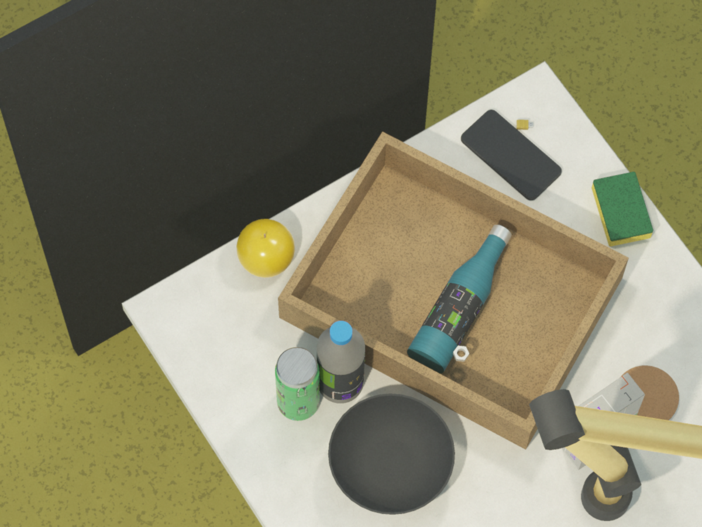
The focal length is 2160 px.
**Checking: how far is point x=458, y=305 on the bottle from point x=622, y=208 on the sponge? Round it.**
About 0.3 m.

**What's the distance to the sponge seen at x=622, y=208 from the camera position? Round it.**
That's 3.1 m.

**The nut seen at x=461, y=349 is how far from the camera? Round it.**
Around 3 m.

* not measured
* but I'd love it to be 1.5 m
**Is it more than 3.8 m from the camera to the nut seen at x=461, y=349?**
no

